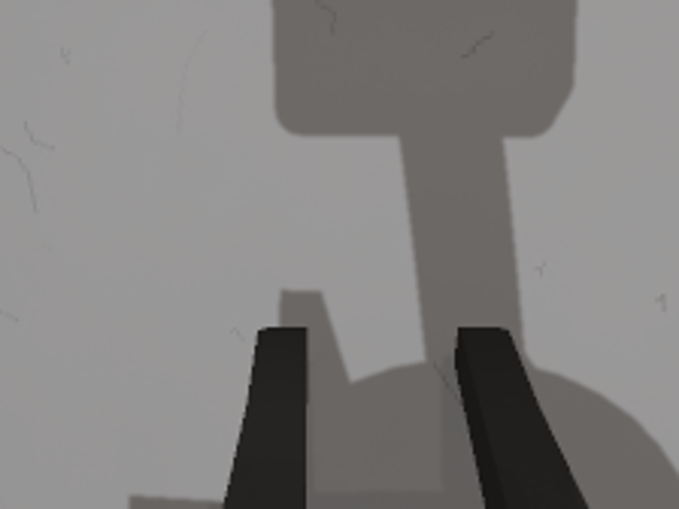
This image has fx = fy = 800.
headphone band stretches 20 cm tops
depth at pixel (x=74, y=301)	13.6 cm
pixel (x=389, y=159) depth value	12.5 cm
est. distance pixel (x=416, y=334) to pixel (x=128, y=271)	4.9 cm
